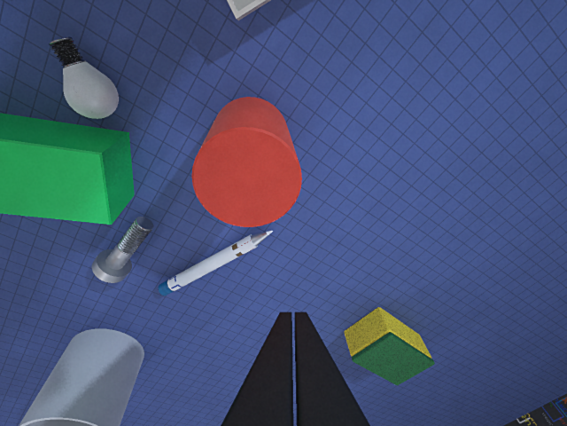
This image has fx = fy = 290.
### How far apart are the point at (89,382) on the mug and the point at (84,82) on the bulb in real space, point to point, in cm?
27.2 cm

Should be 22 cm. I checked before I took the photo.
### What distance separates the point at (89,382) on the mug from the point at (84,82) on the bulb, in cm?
22 cm

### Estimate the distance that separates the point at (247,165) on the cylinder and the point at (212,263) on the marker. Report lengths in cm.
12.3 cm

